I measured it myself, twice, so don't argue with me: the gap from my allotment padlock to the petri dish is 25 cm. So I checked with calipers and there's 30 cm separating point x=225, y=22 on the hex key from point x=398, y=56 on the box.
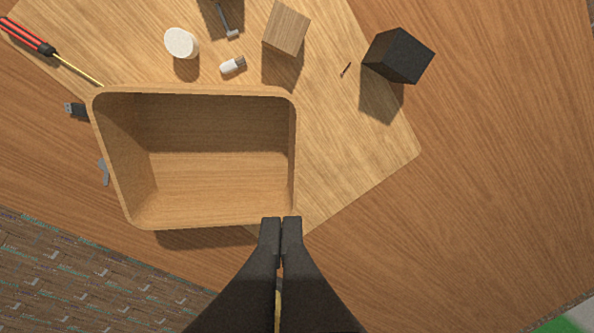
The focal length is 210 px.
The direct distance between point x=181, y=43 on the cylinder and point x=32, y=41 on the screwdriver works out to 22.2 cm.
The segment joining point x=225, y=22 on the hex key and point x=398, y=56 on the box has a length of 30 cm.
